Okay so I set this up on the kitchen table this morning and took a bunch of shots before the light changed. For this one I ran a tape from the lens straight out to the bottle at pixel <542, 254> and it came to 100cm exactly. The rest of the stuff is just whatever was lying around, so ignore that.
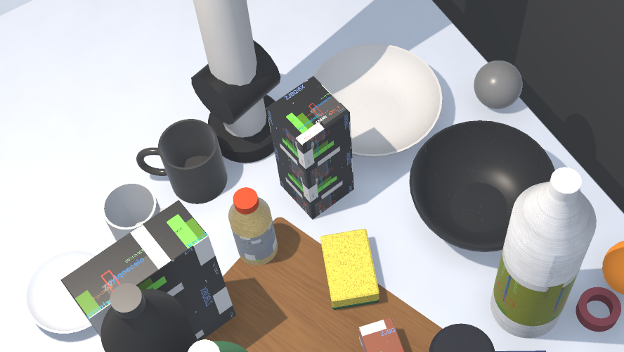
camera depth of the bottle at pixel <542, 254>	100cm
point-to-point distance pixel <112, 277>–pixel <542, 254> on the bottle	45cm
